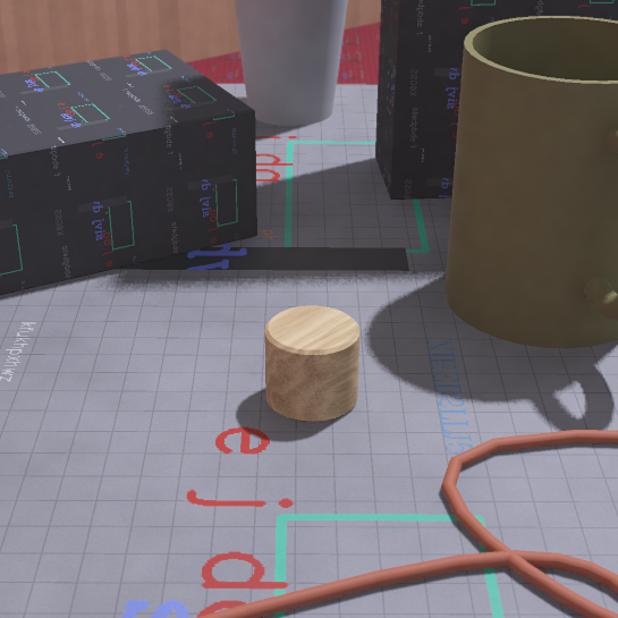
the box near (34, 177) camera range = 48.2 centimetres
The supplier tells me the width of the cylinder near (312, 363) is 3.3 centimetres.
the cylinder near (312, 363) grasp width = 3.3 centimetres
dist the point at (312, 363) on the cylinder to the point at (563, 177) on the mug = 11.6 centimetres
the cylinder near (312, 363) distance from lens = 41.2 centimetres
